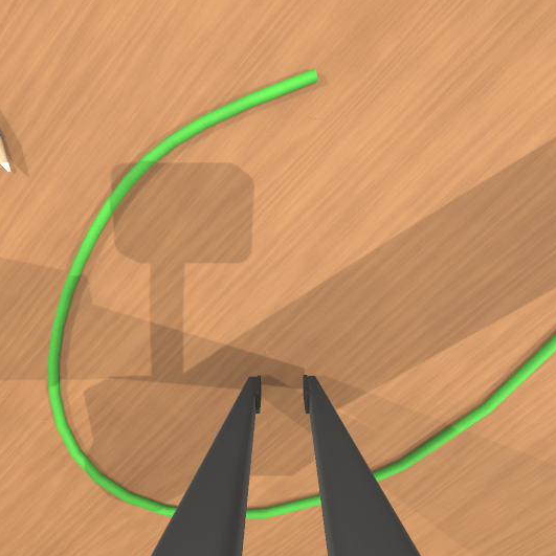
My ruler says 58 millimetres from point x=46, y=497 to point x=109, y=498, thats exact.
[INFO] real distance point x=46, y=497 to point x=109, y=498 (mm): 58
